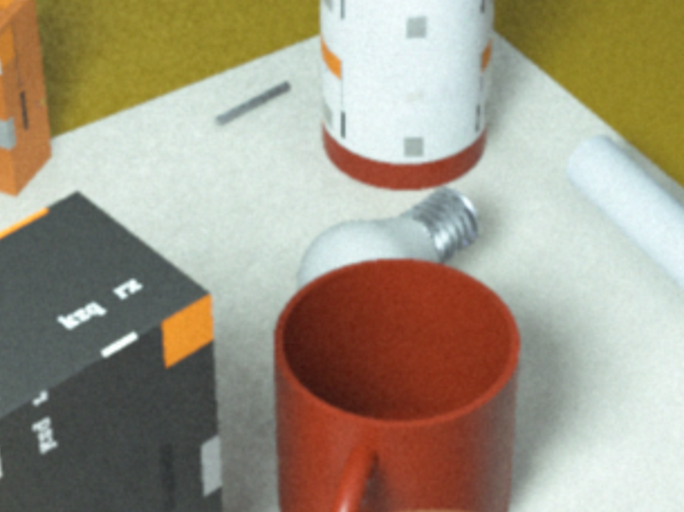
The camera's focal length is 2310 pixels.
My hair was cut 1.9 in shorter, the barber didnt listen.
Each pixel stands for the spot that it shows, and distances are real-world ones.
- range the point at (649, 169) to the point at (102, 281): 13.9 in
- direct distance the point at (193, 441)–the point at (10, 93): 10.3 in
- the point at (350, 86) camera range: 36.7 in
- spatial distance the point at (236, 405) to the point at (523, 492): 4.5 in
